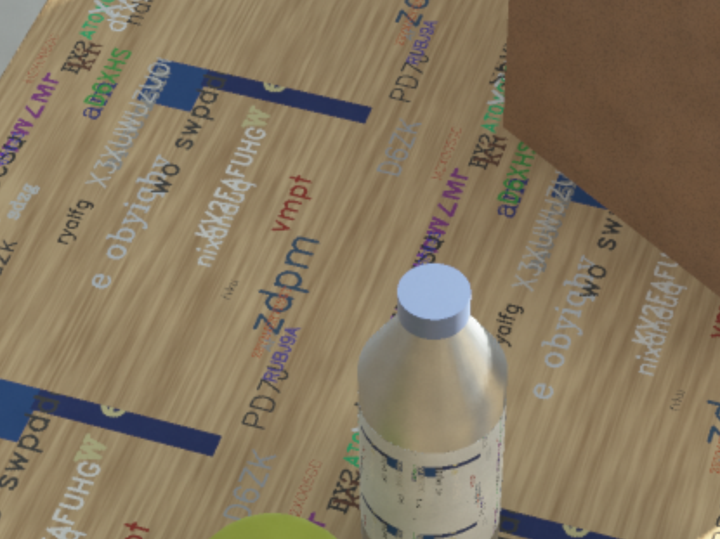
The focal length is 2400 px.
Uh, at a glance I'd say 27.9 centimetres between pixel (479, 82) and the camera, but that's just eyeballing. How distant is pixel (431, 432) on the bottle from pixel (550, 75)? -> Estimated: 27.7 centimetres.
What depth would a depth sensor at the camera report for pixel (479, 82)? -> It's 129.4 centimetres away.
